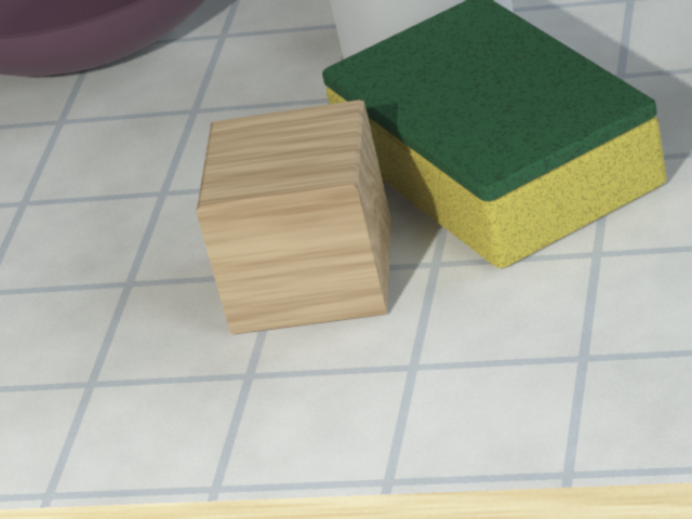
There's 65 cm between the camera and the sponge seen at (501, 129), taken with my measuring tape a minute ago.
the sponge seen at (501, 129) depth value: 65 cm
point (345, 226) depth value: 62.2 cm
